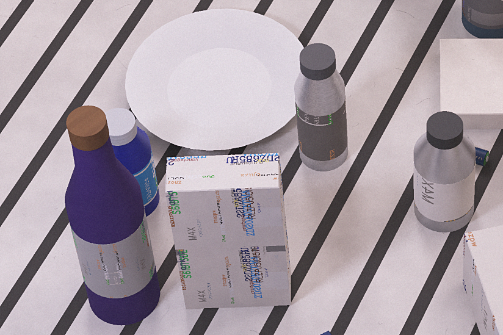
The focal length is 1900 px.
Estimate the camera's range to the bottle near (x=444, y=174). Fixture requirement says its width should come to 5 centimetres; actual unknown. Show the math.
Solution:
True span ~ 5.0 cm
Edge pixels: (413, 171), (474, 171)
Span in the image = 474 - 413 = 61 px
Distance = focal length * true span / span in the image = 1900 * 5.0 / 61 = 155.7 cm
